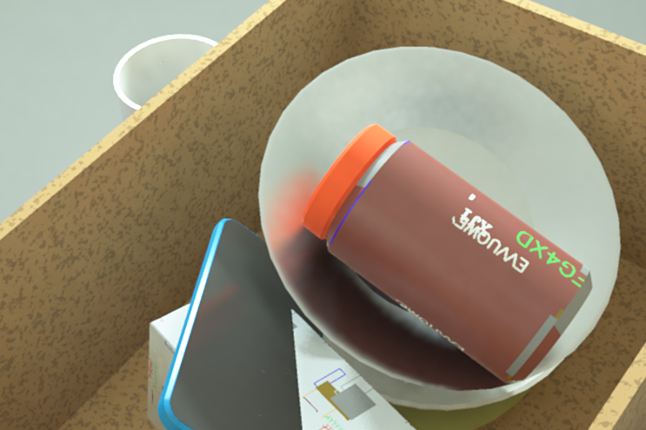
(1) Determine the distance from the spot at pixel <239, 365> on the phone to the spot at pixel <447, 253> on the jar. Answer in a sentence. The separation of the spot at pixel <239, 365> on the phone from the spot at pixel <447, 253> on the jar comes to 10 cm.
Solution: A string stretched from the spot at pixel <239, 365> on the phone to the spot at pixel <447, 253> on the jar would measure 10 cm.
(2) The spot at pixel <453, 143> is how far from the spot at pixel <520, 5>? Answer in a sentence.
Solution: Between the spot at pixel <520, 5> and the spot at pixel <453, 143>, the distance is 8.6 cm.
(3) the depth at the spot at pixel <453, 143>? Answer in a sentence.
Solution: The spot at pixel <453, 143> has a depth from the camera of 57.9 cm.
